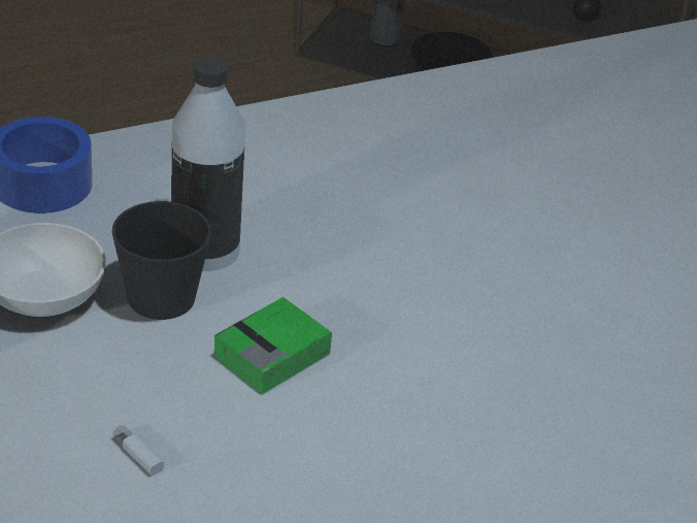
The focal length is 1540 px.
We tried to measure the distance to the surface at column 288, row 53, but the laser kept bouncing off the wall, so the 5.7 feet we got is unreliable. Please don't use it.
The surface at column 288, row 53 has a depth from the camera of 10.6 feet.
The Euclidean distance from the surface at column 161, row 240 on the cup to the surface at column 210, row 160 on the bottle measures 0.3 feet.
